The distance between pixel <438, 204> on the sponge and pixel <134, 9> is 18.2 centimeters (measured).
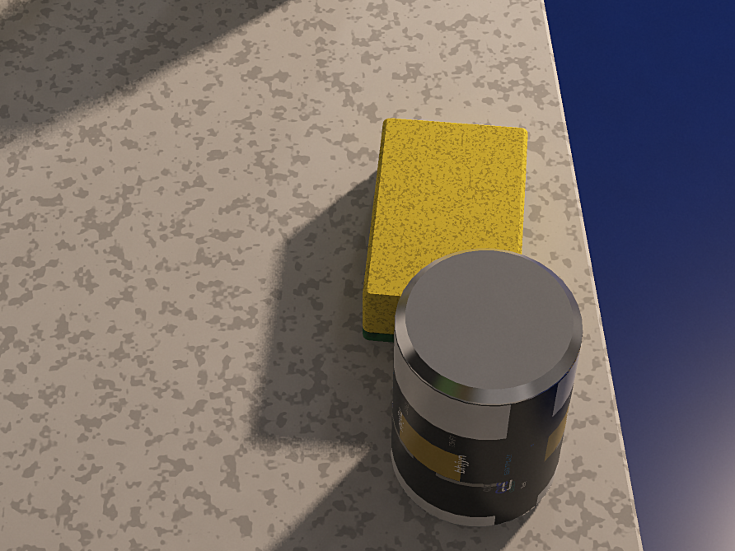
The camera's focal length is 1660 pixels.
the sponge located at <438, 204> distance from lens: 61.1 centimeters
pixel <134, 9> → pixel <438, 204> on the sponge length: 18.2 centimeters
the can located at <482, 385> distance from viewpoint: 49.7 centimeters
